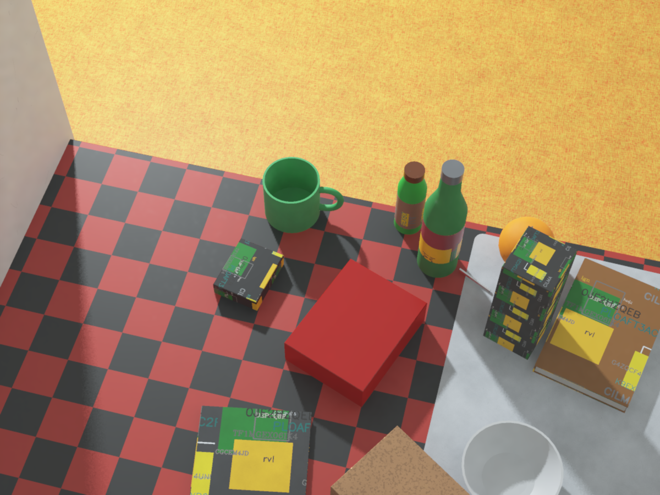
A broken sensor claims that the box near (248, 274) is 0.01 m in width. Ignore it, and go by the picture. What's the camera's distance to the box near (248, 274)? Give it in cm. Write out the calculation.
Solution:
Physical size: about 7.5 cm
Endpoints: (227, 261), (270, 286)
Size in the image = sqrt((270 - 227)^2 + (286 - 261)^2) = 50 px
Focal length: about 1090 px
Depth = focal length * physical size / size in the image = 1090 * 7.5 / 50 = 163.5 cm
